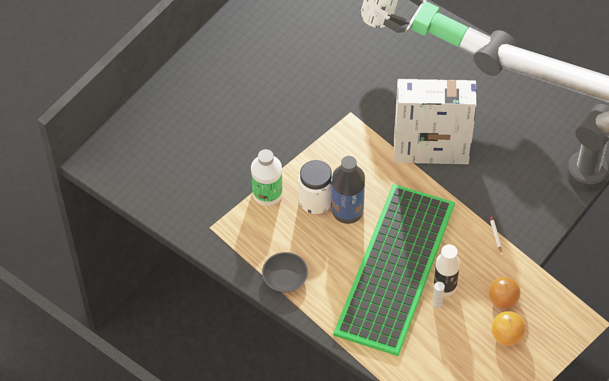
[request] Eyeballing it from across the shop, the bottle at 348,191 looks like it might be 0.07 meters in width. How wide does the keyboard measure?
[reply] 0.13 meters
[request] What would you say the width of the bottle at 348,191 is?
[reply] 0.06 meters
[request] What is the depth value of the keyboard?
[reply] 3.22 meters
